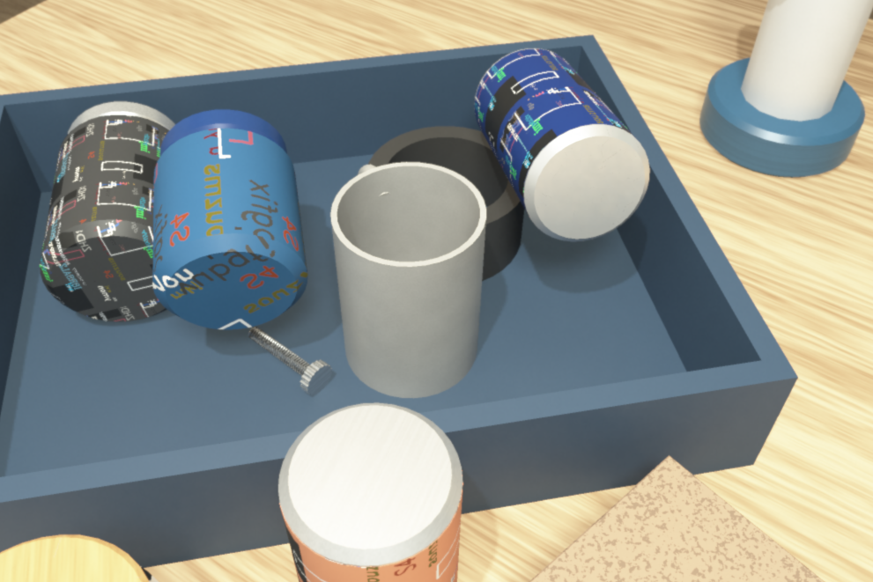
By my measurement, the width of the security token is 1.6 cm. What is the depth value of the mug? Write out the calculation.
Real span ~ 7.2 cm
Opposite edges: (337, 279), (481, 279)
Span in the image = 481 - 337 = 144 px
Focal length ~ 870 px
Distance from the camera = focal length * real span / span in the image = 870 * 7.2 / 144 = 43.5 cm
